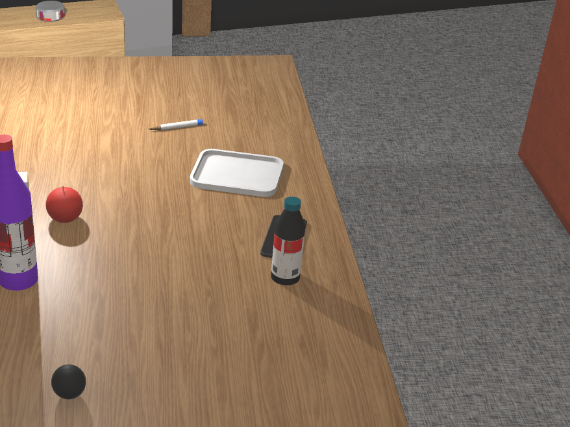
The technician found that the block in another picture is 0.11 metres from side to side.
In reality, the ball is 0.05 metres wide.
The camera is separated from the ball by 1.55 metres.
